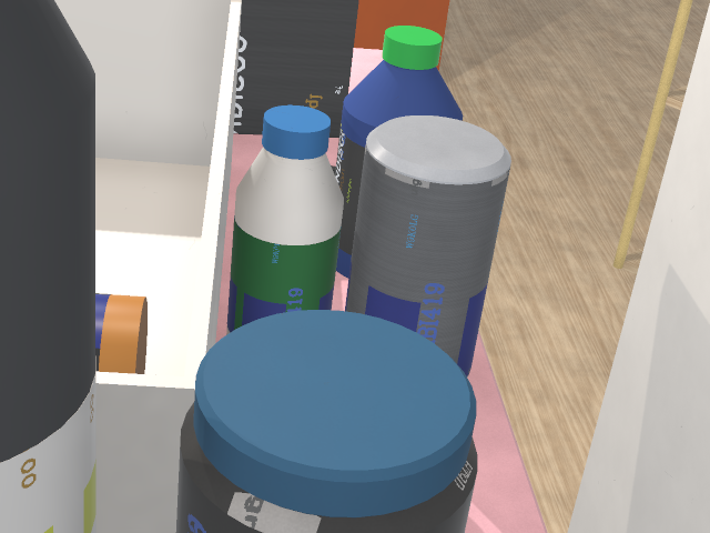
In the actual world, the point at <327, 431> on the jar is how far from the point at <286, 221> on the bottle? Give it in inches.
9.4 inches
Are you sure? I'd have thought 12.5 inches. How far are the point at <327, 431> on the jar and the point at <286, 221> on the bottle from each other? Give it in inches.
9.4 inches
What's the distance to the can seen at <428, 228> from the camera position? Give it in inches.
20.2 inches
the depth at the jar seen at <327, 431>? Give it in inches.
11.5 inches
